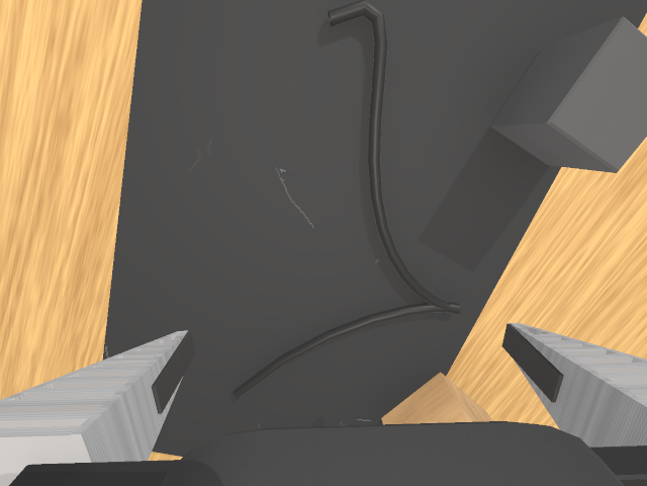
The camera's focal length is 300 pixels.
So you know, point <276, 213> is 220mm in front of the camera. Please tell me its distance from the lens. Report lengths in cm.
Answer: 22 centimetres
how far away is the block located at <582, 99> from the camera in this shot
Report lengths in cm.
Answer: 15.4 centimetres
